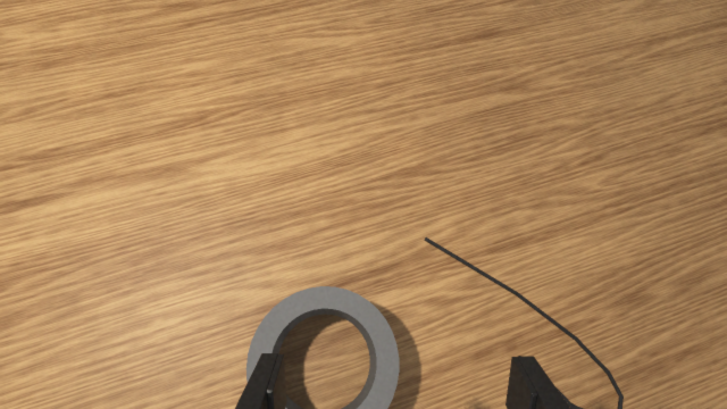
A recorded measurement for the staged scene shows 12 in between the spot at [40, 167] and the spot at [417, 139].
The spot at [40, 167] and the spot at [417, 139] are 12 in apart.
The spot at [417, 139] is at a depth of 14.2 in.
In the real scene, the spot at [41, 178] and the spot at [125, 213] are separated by 2.8 in, point to point.
